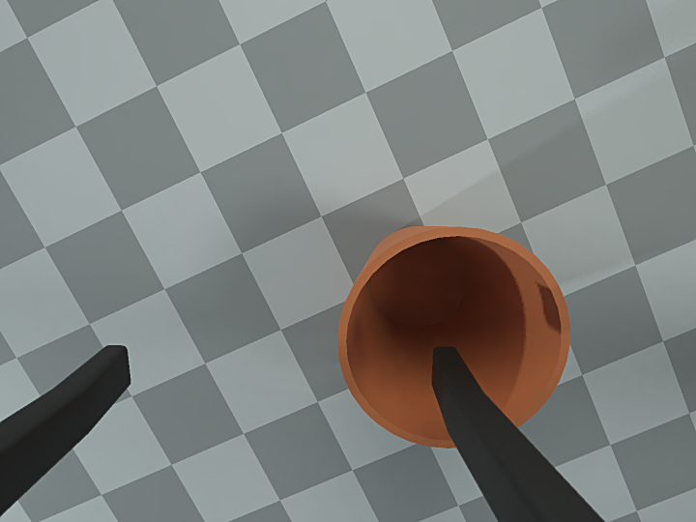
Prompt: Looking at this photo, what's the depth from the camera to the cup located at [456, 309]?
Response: 26.3 cm.

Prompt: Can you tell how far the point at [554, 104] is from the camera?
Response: 24.9 cm.

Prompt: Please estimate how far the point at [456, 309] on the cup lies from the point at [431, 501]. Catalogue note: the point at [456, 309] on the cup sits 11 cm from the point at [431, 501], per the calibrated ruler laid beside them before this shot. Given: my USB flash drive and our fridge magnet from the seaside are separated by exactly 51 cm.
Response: 11 cm.

